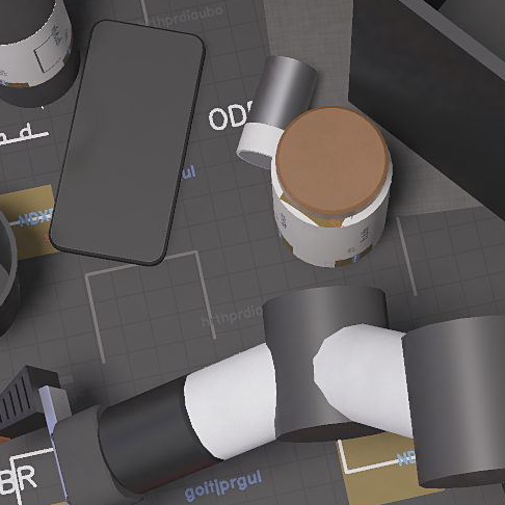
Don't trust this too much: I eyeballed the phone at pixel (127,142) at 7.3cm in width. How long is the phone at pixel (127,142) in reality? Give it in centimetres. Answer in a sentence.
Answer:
The overall length of the phone at pixel (127,142) works out to 14.5cm.
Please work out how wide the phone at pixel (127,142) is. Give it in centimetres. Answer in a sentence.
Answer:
The physical width of the phone at pixel (127,142) comes out to 7cm.
